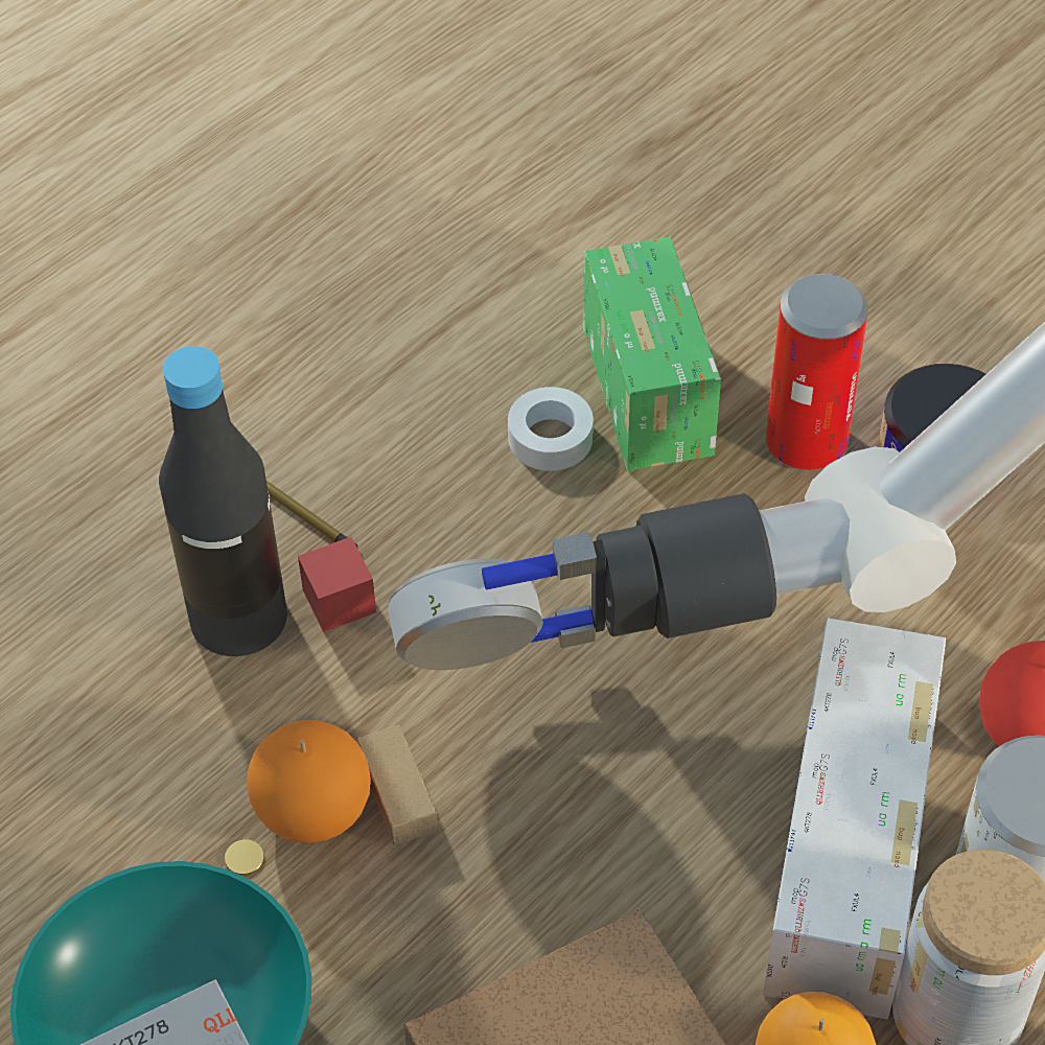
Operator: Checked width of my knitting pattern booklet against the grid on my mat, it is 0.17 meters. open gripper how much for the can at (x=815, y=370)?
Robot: 0.05 meters, roughly.
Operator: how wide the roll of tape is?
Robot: Probably around 0.05 meters.
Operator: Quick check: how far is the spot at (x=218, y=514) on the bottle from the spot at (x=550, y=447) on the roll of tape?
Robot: Estimated: 0.26 meters.
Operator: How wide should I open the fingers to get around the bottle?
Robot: That'd be about 0.06 meters.
